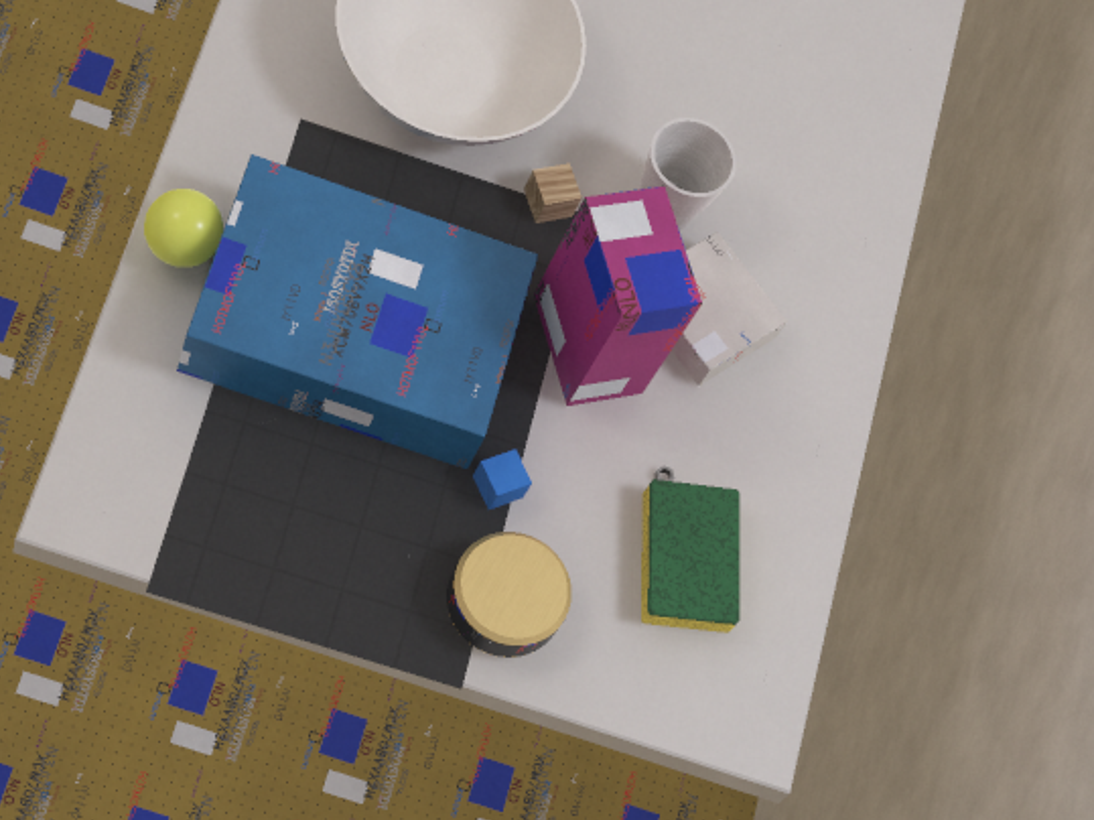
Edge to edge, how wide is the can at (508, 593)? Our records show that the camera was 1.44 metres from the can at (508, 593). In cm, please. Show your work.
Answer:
Distance from the camera = 144.0 cm (given)
Opposite edges: (458, 561), (556, 626)
Span in pixels = √((556 - 458)² + (626 - 561)²) = 118 px
Focal length ≈ 2580 px
Real span = distance from the camera × span in pixels / focal length = 144.0 × 118 / 2580 = 6.6 cm
